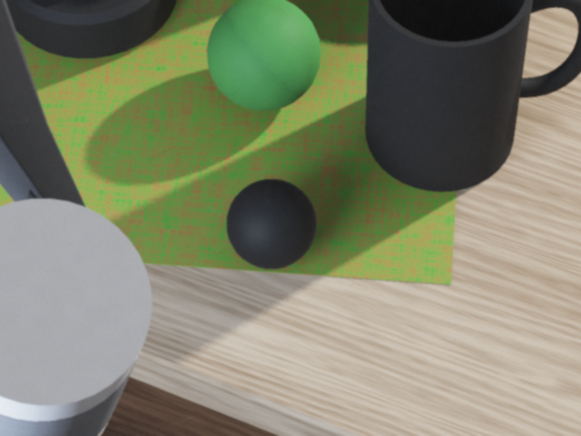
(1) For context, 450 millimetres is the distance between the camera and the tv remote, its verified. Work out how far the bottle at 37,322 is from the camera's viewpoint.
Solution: 436 millimetres
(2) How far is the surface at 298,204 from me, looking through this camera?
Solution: 922 millimetres
